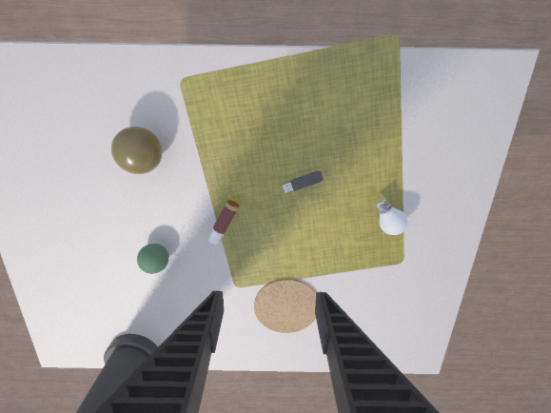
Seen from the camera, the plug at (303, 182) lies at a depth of 39.4 cm.
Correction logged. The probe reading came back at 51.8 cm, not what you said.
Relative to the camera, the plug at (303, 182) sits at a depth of 51.8 cm.
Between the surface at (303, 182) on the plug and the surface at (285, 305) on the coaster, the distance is 27 cm.
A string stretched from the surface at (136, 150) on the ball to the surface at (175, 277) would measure 27.9 cm.
